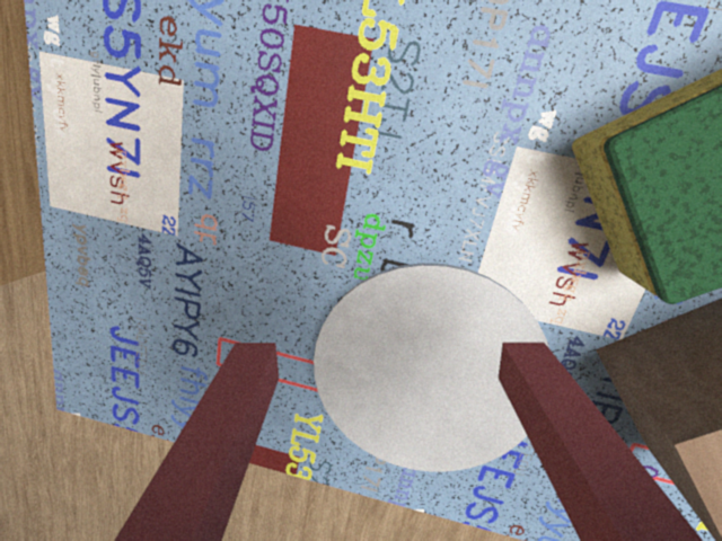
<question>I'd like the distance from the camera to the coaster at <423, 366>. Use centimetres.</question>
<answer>17.5 centimeters</answer>
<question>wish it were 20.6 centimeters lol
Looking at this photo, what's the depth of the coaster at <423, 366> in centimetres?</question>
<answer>17.5 centimeters</answer>
